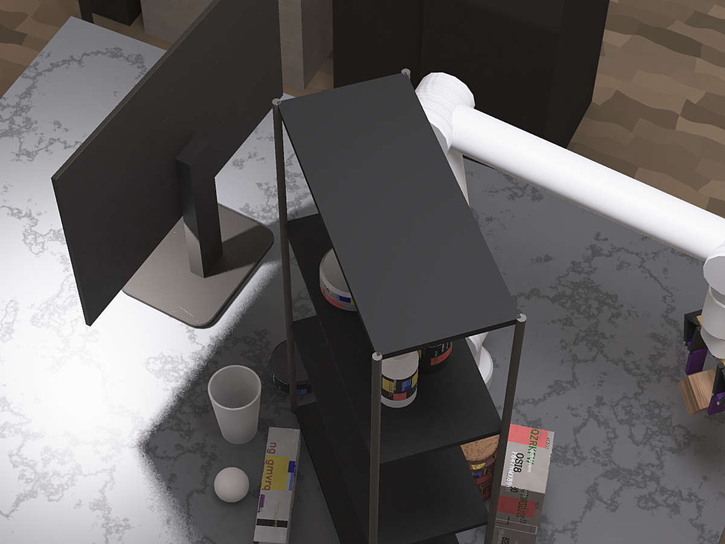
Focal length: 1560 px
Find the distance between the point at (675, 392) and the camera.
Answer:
Measured from the camera, the point at (675, 392) is 7.7 feet away.
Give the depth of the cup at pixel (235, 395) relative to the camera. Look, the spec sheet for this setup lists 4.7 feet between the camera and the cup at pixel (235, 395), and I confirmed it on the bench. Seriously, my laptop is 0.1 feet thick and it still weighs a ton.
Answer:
Relative to the camera, the cup at pixel (235, 395) sits at a depth of 4.7 feet.
